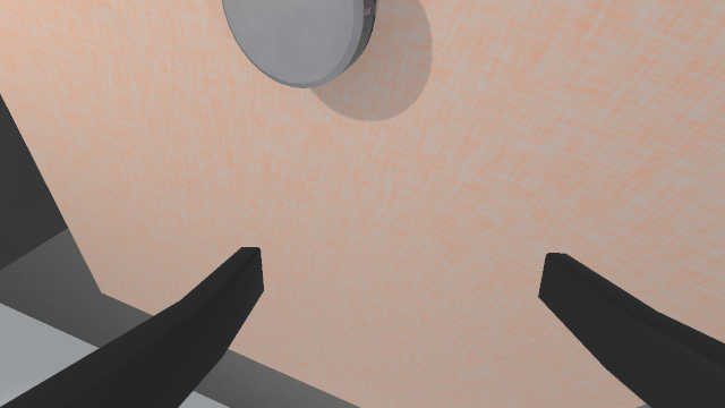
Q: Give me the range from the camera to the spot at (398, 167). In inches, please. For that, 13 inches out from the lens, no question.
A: 13
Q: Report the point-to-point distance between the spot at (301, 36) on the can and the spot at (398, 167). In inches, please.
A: 6.1
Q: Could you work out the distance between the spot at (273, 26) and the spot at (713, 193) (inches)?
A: 15.1
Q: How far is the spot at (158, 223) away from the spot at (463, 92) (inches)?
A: 20.4
